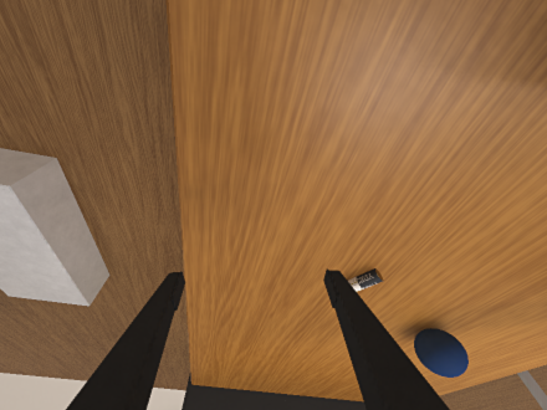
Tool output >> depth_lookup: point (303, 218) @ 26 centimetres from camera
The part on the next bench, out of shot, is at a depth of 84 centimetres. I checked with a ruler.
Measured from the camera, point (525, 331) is 45 centimetres away.
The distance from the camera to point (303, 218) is 26 centimetres.
